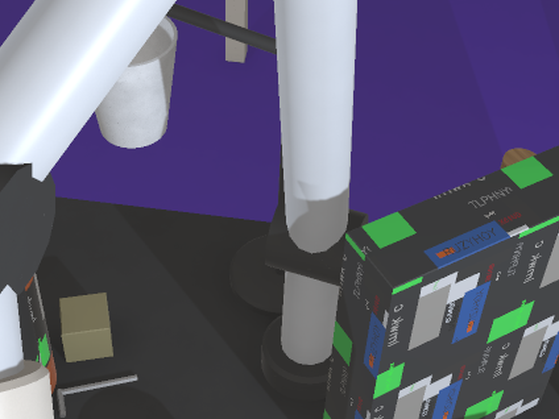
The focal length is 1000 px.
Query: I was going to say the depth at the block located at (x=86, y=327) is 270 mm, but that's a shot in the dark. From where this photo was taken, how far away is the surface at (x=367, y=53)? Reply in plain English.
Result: Measured from the camera, the surface at (x=367, y=53) is 2753 mm away.
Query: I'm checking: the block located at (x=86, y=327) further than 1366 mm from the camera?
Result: nope
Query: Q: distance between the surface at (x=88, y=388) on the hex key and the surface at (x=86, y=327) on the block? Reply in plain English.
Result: Taking depth into account, the surface at (x=88, y=388) on the hex key and the surface at (x=86, y=327) on the block are 55 mm apart.
